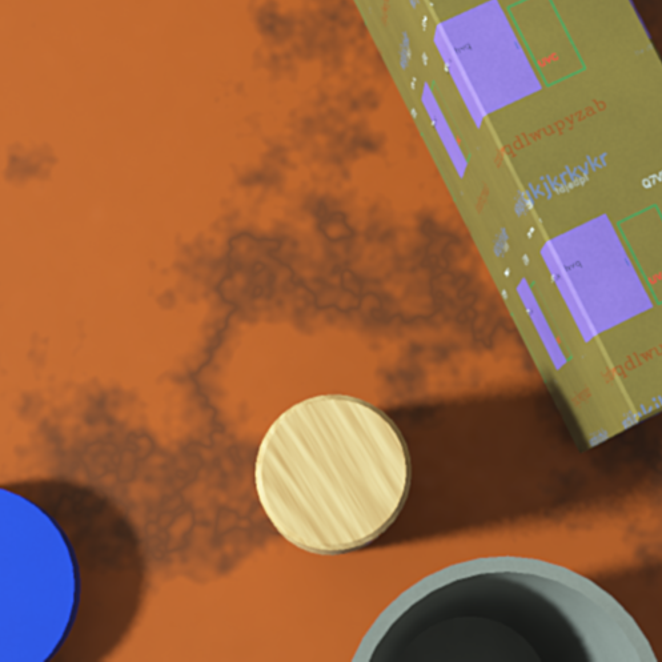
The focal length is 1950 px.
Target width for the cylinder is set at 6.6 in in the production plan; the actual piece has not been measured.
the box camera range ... 16.4 in.
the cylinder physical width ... 1.3 in.
